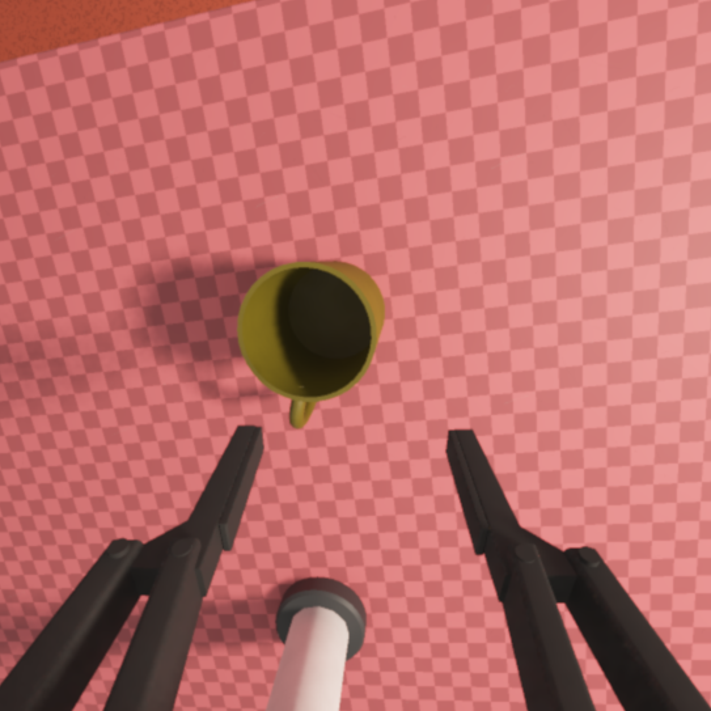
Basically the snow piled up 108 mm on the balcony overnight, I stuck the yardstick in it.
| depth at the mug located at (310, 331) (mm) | 340 |
